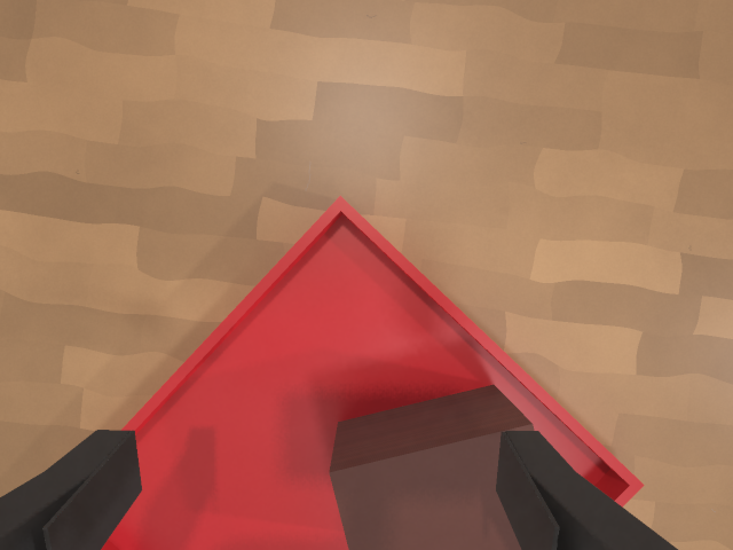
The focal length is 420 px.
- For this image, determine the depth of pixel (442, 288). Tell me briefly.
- Estimated at 17 centimeters.
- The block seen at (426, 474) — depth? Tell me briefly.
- It's roughly 13 centimeters from the lens.
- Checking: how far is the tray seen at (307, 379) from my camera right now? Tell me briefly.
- It's roughly 17 centimeters from the lens.
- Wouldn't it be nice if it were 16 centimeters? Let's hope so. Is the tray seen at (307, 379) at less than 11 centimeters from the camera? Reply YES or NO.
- NO
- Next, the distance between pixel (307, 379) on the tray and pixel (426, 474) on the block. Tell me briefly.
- I get 6 centimeters.
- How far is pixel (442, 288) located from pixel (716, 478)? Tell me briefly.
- Close to 14 centimeters.
